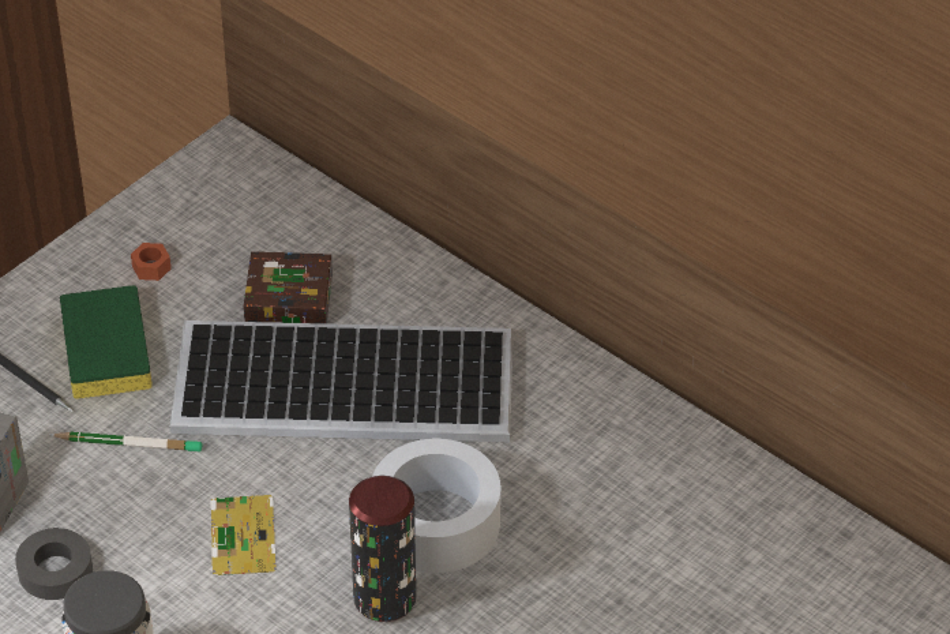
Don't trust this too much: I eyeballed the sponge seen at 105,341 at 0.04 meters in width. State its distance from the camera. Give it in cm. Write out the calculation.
Real size ≈ 7.1 cm
Opposite edges: (66, 347), (144, 336)
Apparent size = √((144 − 66)² + (347 − 336)²) = 79 px
Focal length ≈ 2730 px
Distance = focal length × real size ÷ apparent size = 2730 × 7.1 ÷ 79 = 245.4 cm
